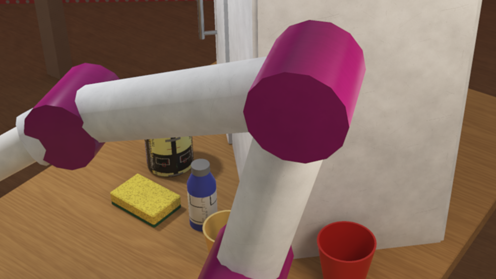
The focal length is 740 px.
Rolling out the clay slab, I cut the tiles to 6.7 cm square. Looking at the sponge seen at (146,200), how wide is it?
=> Just about 7.1 cm.
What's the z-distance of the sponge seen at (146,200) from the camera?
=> That's 125.6 cm.
